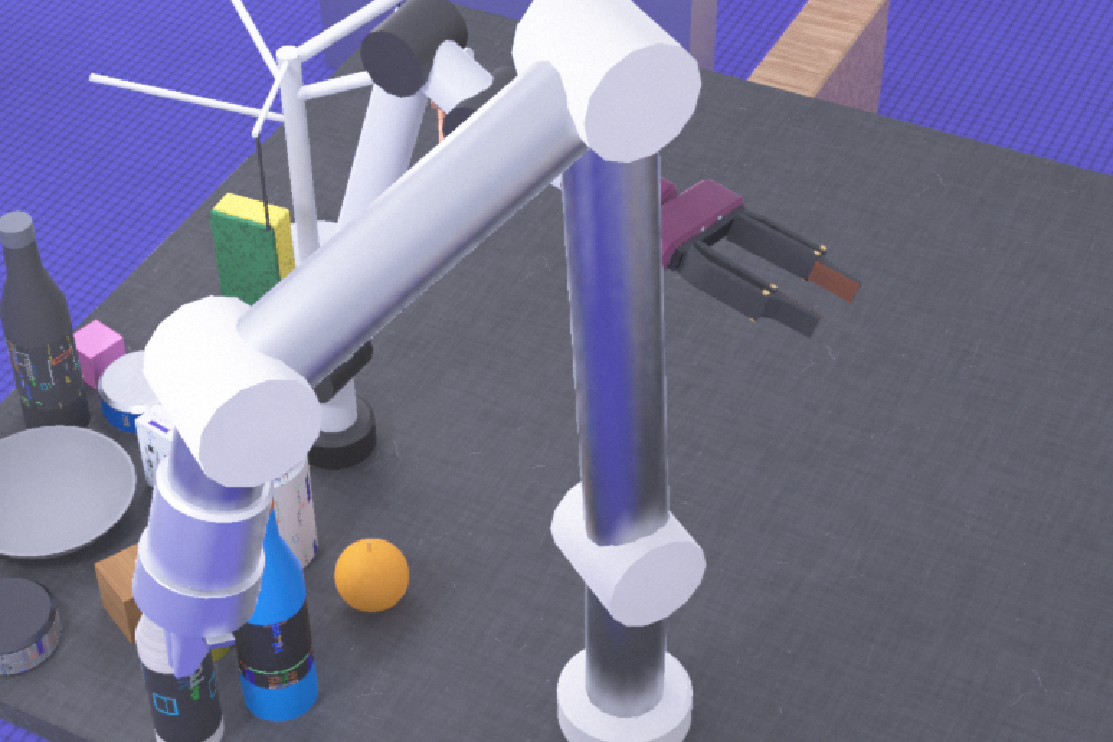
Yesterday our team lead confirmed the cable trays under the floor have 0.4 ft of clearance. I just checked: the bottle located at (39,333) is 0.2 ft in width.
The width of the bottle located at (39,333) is 0.2 ft.
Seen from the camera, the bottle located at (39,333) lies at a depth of 6.6 ft.
